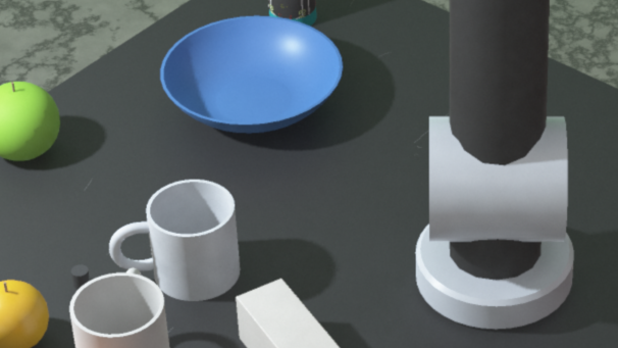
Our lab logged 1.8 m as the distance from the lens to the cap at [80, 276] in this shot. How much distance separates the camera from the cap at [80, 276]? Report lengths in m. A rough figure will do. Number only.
1.8
